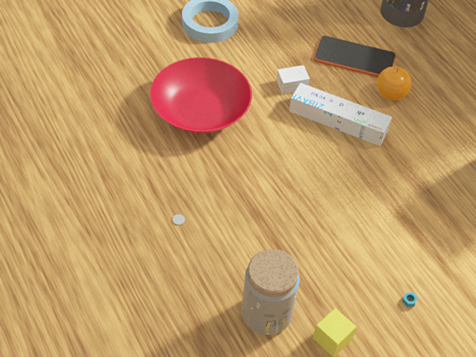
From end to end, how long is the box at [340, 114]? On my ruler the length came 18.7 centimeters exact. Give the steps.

Actual span = 18.7 cm (as stated)
No estimate is needed, so the answer is 18.7 cm.
